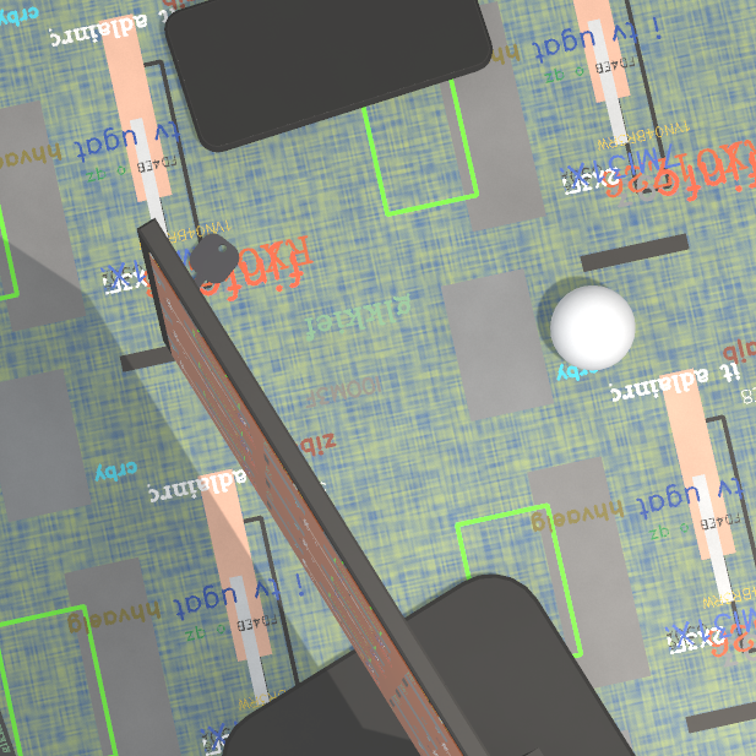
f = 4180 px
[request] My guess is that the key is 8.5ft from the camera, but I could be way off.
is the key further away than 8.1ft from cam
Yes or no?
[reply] no
